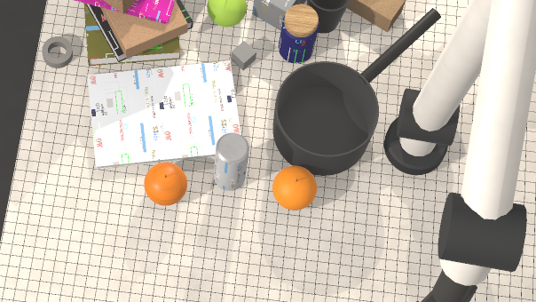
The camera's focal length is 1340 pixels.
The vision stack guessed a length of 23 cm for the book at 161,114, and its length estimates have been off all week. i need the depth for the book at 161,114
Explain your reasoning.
Actual size ≈ 24.7 cm
Edges: (91, 122), (236, 107)
Apparent size = √((236 − 91)² + (122 − 107)²) = 146 px
Depth = focal length × actual size / apparent size = 1340 × 24.7 / 146 = 226.7 cm
